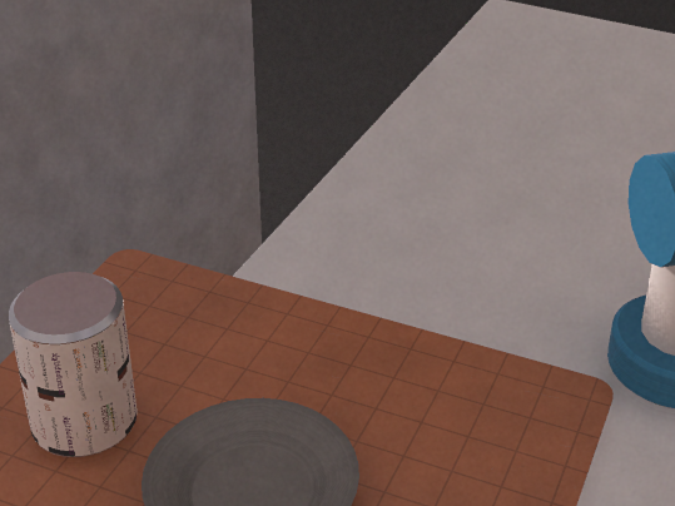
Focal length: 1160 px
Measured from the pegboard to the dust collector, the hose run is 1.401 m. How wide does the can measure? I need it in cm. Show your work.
Distance ≈ 77.2 cm
Endpoints: (20, 373), (129, 355)
Span in the image = √((129 - 20)² + (373 - 355)²) = 110 px
Physical span = distance × span in the image / focal length = 77.2 × 110 / 1160 = 7.3 cm
